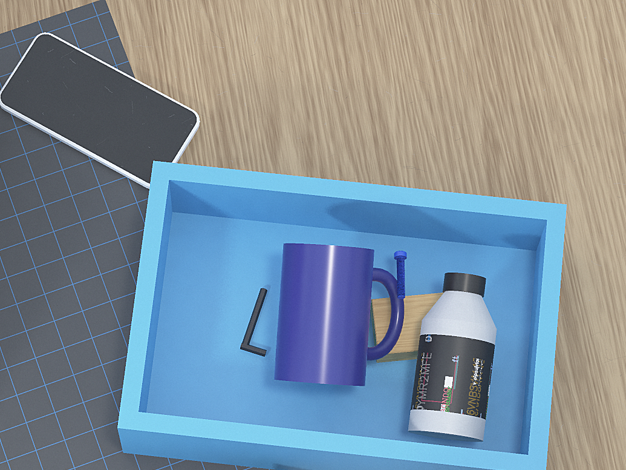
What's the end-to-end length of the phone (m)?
0.15 m
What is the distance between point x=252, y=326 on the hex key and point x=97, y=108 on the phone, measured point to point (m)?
0.21 m
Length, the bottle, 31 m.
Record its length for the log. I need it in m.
I think there's been a mix-up: it looks like 0.12 m, not 31 m.
